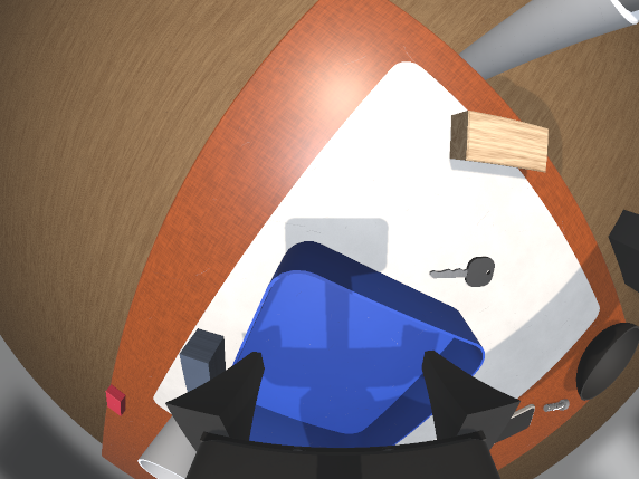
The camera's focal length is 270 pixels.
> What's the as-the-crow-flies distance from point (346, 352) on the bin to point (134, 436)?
0.516 metres
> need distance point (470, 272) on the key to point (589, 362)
0.241 metres
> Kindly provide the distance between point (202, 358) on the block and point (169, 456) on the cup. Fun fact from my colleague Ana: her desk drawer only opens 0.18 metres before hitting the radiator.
0.155 metres
